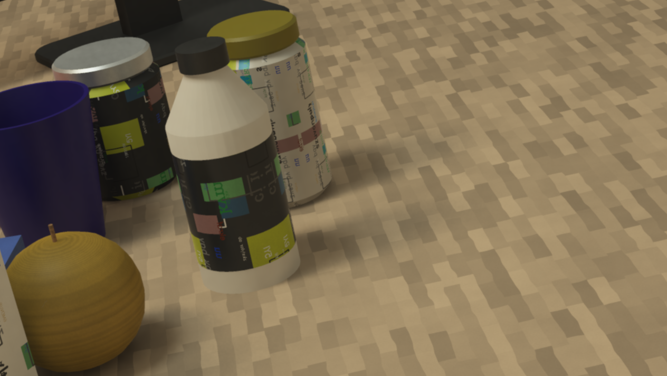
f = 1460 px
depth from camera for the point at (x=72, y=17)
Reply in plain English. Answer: The depth is 1585mm.
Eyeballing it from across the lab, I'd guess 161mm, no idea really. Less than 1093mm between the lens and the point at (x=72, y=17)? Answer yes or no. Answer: No.
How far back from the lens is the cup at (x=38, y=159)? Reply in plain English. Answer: It's 936mm away.
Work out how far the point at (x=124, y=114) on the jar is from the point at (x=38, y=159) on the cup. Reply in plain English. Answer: Roughly 106mm.
